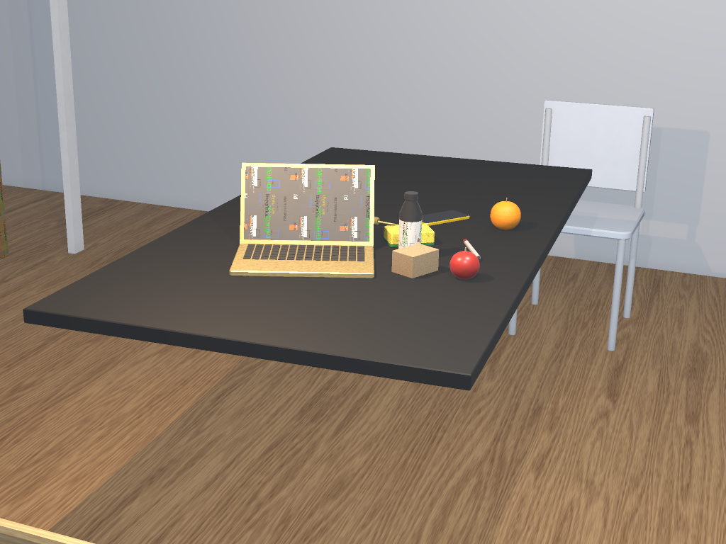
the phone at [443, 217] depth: 2.61 m
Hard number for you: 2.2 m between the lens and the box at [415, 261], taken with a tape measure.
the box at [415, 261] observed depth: 2.2 m
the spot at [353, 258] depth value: 2.29 m
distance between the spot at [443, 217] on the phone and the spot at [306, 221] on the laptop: 0.42 m
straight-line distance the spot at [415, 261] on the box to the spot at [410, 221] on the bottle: 0.13 m
